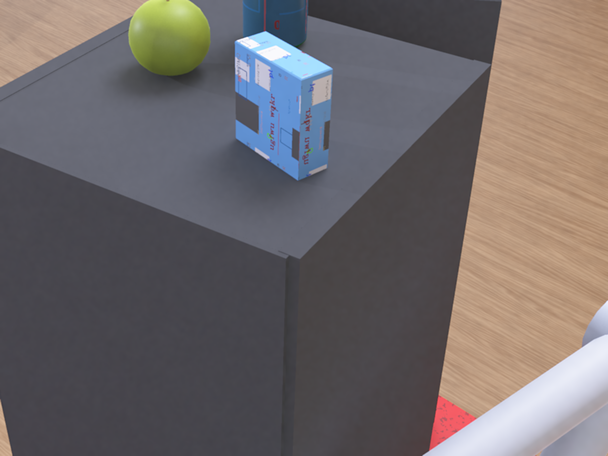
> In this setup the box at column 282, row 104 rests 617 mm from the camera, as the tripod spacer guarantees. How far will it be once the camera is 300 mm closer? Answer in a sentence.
Going by the figure you gave, it's 317 mm.
